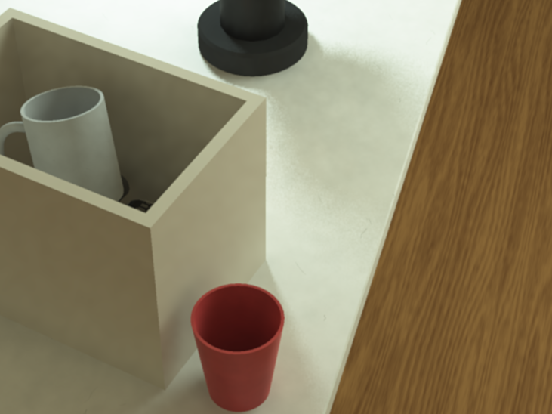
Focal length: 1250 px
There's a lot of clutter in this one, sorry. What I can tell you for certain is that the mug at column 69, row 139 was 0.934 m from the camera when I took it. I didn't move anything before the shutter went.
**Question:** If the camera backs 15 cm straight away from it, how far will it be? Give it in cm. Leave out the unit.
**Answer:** 108.4

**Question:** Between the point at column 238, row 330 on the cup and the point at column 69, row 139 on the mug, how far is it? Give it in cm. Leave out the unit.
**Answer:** 19.3

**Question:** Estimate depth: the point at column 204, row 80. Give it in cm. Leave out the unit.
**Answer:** 95.6

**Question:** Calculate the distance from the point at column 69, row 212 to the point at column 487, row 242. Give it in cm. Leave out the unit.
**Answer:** 113

